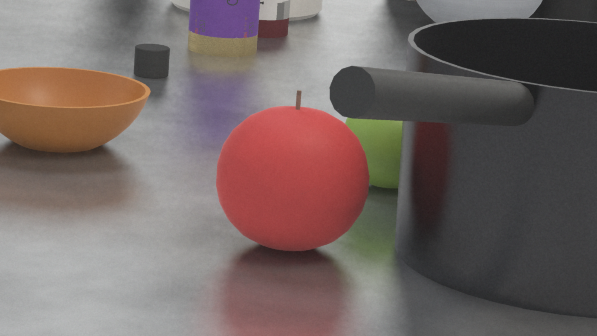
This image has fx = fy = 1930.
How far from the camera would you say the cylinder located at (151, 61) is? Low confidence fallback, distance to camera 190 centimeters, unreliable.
approximately 141.8 centimeters
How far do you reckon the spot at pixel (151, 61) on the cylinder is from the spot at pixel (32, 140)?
approximately 25 centimeters
